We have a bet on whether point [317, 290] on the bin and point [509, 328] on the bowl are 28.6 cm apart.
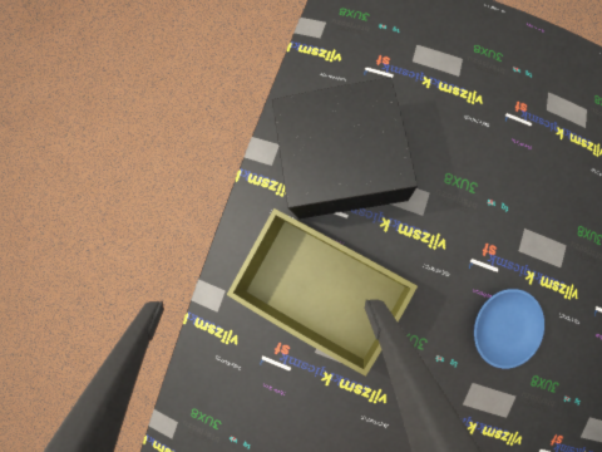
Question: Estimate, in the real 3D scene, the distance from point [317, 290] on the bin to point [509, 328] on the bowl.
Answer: Approximately 25.1 cm

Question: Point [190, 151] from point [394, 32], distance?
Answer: Approximately 103.3 cm

